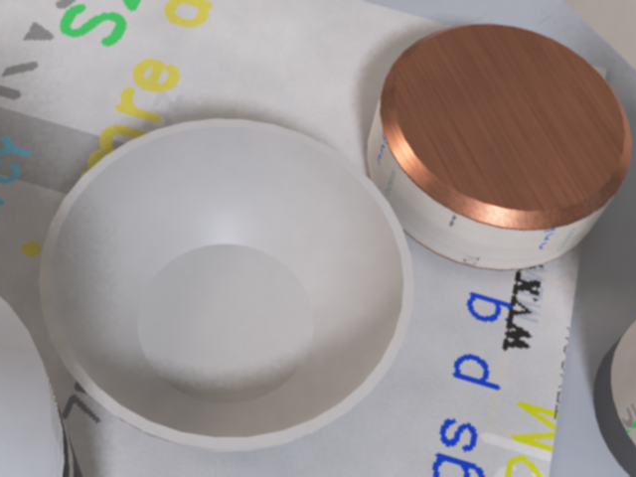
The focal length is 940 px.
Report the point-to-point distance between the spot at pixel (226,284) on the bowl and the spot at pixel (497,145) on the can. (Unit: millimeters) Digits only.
97
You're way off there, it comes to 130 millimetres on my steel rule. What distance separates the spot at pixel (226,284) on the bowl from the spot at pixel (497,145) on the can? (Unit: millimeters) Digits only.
130
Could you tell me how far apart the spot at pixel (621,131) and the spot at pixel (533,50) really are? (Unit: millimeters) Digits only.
56
